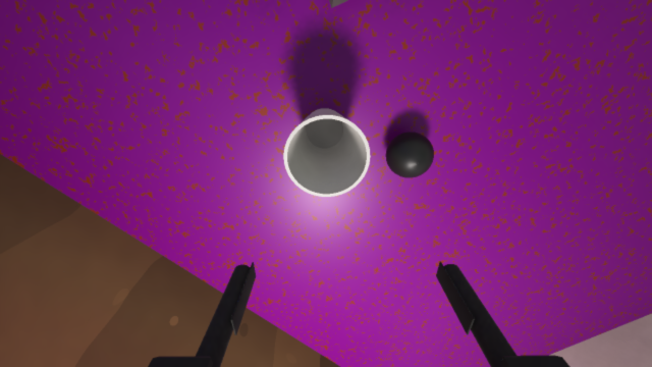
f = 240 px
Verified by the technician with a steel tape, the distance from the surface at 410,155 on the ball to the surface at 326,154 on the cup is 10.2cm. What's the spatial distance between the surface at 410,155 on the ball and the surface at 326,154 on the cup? 10.2cm.
